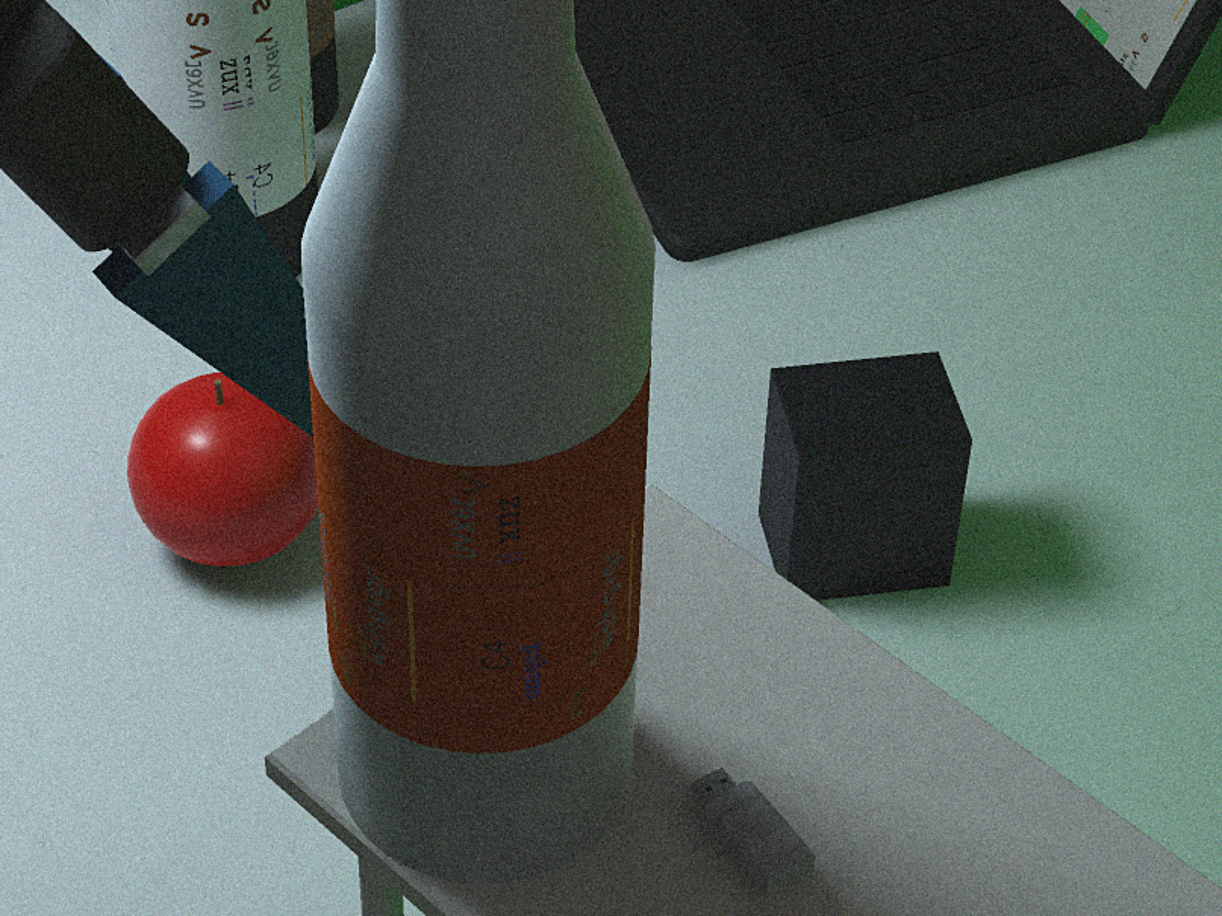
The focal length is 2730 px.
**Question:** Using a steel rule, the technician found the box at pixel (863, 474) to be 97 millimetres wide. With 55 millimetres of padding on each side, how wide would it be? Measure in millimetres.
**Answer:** 207 millimetres

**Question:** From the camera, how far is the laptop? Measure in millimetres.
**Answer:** approx. 1543 millimetres

